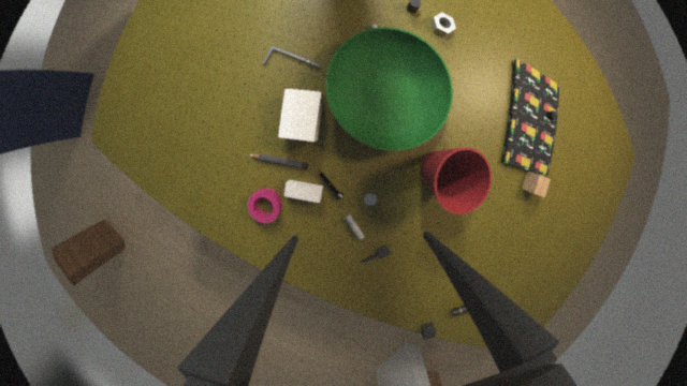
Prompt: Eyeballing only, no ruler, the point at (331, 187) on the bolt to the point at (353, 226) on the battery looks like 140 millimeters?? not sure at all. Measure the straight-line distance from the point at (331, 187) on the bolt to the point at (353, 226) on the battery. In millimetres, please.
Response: 69 millimeters

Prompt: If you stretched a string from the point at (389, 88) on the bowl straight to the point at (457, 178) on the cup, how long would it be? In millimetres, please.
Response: 165 millimeters

